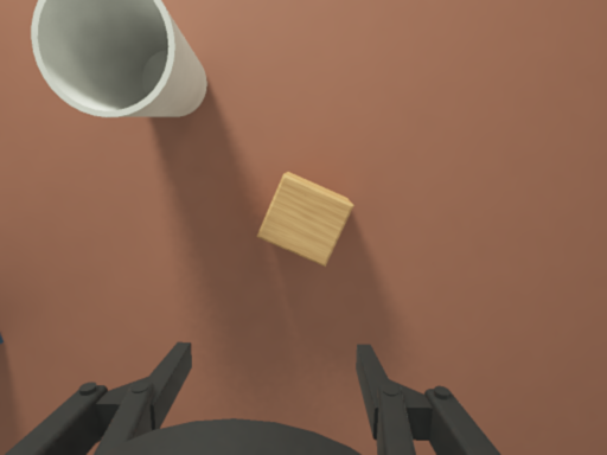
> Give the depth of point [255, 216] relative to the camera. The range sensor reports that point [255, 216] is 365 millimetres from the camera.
365 millimetres
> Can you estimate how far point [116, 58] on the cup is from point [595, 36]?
408 millimetres
